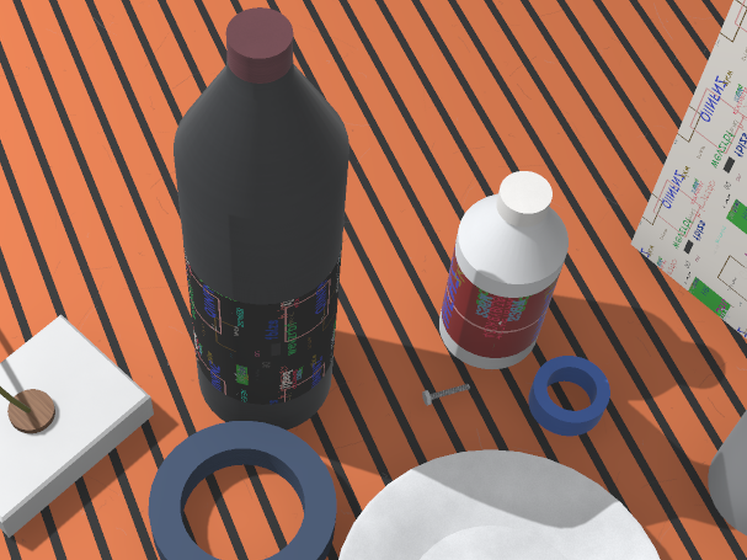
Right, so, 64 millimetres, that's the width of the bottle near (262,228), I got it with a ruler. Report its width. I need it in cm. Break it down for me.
Physical span ≈ 6.4 cm (as stated)
Answer: 6.4 cm
